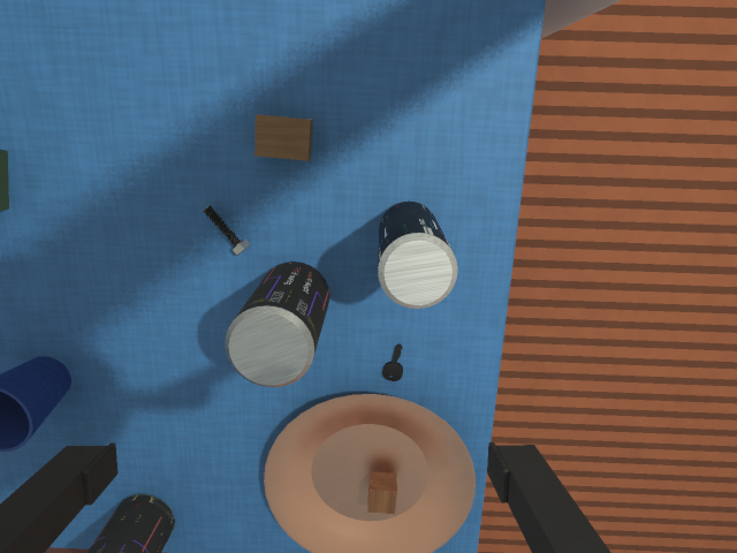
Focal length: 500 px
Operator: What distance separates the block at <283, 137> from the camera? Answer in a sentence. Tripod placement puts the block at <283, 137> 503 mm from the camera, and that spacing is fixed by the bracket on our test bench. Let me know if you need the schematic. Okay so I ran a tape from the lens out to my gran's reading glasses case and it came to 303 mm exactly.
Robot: In camera coordinates, the block at <283, 137> has a depth of 503 mm.
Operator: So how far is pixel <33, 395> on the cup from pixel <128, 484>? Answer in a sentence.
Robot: Measured in 3D, the distance from pixel <33, 395> on the cup to pixel <128, 484> is 197 mm.
